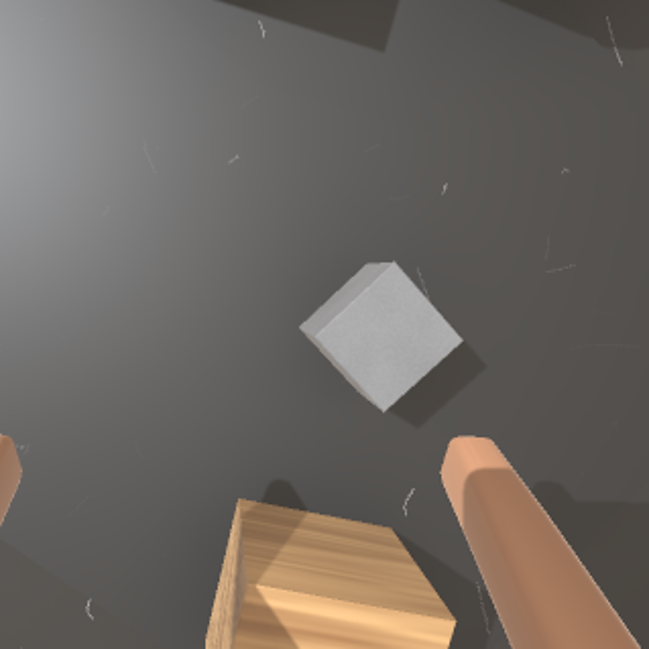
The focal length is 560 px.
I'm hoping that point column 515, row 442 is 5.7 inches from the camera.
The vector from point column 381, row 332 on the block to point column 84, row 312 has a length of 3.9 inches.
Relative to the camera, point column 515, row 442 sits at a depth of 8.5 inches.
